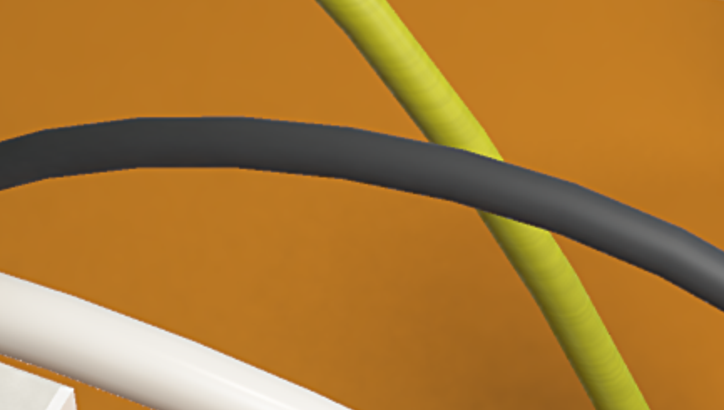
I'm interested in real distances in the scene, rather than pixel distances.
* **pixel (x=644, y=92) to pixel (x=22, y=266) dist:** 0.18 meters
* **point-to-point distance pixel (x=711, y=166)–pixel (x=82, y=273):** 0.17 meters
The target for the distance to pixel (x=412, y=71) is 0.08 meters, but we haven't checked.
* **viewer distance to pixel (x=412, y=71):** 0.55 meters
